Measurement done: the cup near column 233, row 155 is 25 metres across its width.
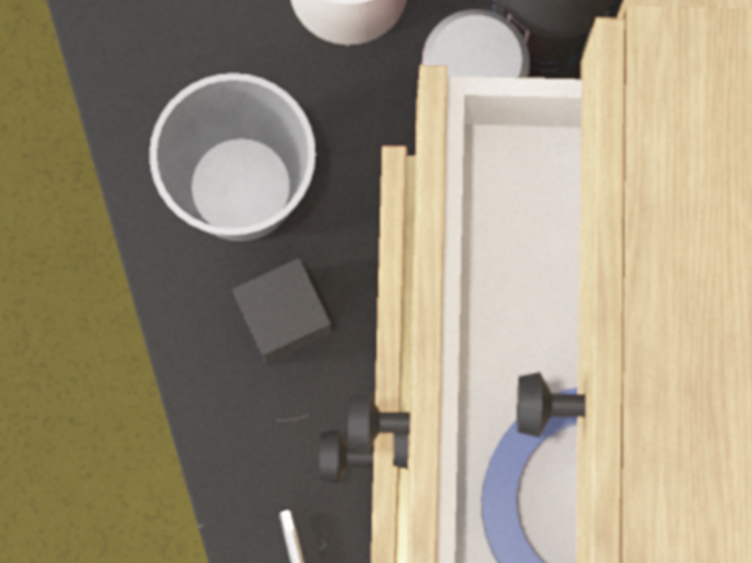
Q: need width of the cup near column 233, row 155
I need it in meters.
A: About 0.09 metres, going by the photo. Is 25 metres a typo?
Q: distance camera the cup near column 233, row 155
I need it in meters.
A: Approx. 1.35 metres
